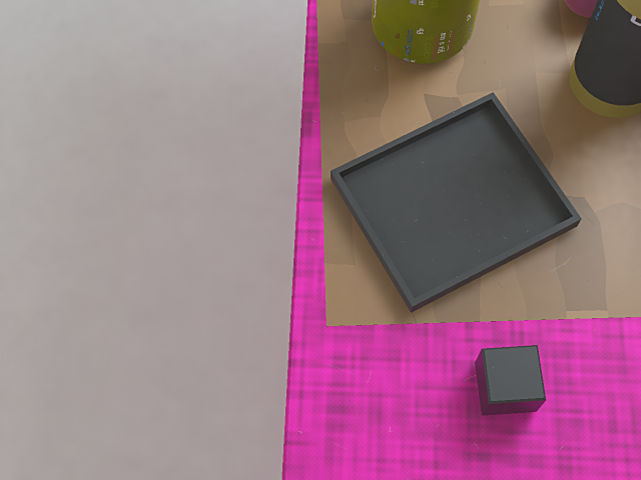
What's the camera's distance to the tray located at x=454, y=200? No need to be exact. approximately 59 cm
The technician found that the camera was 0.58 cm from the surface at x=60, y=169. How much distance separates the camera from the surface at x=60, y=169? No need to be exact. About 139 cm, going by the photo. Is 0.58 cm a typo?
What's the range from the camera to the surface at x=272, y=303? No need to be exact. approximately 131 cm
